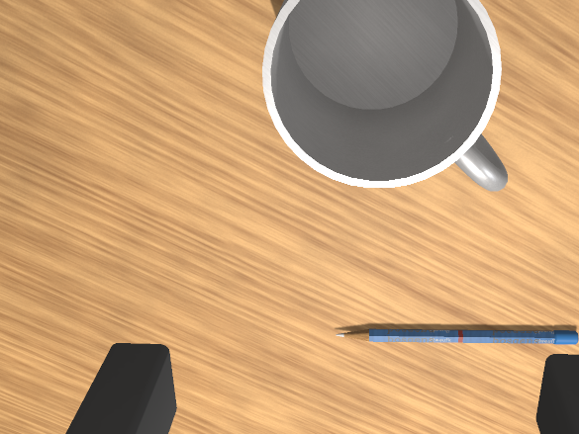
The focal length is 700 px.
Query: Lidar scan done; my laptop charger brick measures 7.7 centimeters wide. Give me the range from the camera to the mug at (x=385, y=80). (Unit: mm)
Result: 333 mm.
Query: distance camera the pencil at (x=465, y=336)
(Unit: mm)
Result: 392 mm.
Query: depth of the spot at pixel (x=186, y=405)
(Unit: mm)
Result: 438 mm.
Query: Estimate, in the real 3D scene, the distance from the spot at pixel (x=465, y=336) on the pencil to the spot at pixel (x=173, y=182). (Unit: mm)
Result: 182 mm.
